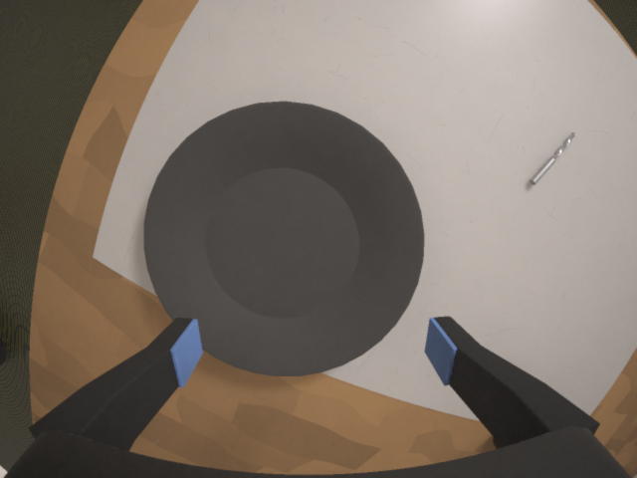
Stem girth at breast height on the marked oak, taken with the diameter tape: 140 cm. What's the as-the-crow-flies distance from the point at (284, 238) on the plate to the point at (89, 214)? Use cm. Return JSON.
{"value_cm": 16.1}
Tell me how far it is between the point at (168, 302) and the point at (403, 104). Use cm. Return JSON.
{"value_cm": 21}
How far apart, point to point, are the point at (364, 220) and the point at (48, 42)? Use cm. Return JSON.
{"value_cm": 163.2}
